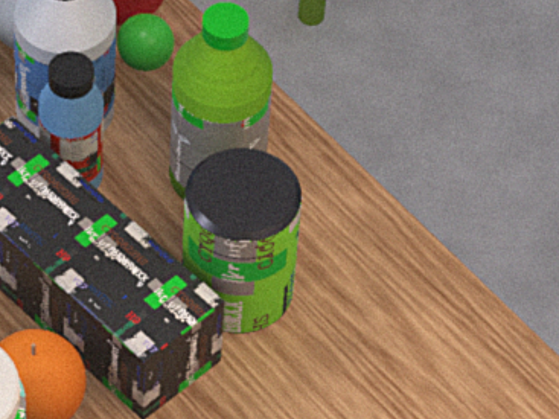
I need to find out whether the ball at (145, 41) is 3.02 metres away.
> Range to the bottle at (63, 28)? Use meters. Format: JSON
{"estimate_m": 2.16}
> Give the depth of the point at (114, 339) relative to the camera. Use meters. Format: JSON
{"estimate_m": 2.08}
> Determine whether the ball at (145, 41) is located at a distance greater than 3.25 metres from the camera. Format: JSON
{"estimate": false}
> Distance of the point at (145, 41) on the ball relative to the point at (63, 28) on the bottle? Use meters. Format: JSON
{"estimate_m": 0.11}
